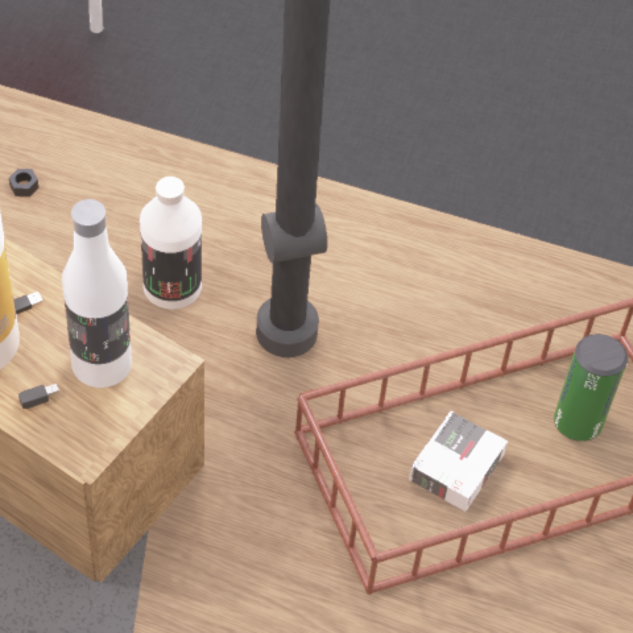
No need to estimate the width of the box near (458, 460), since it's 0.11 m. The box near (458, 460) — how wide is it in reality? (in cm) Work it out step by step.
Real size = 11.0 cm (as stated)
There's nothing to calculate: the width is 11.0 cm.
